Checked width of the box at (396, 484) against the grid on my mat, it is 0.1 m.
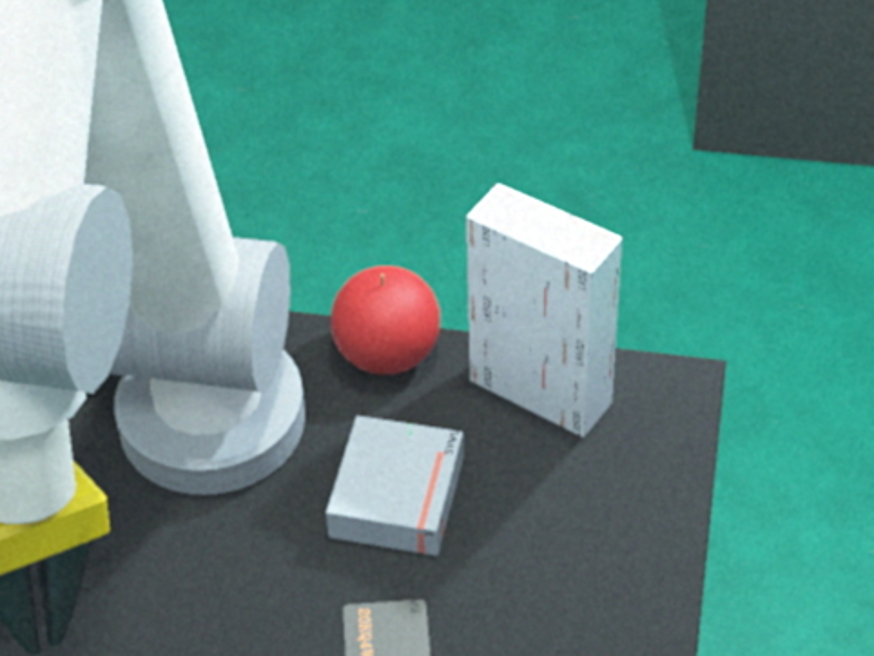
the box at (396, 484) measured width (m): 0.1
